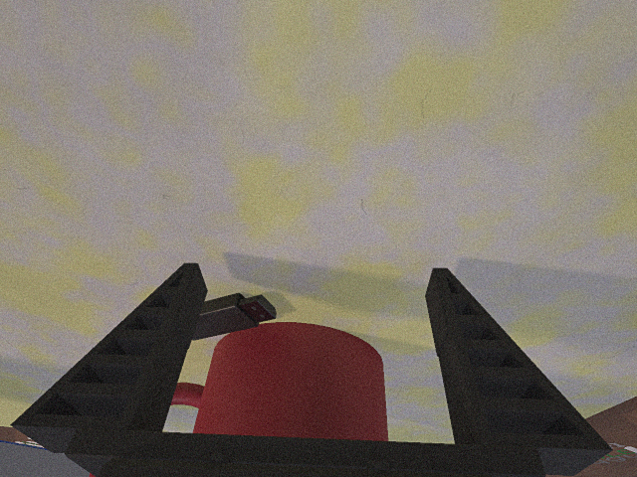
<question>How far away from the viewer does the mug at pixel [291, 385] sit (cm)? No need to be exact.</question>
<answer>15</answer>
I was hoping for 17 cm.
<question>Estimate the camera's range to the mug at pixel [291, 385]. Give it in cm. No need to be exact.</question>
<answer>15</answer>
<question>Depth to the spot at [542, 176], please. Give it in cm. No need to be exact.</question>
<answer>10</answer>
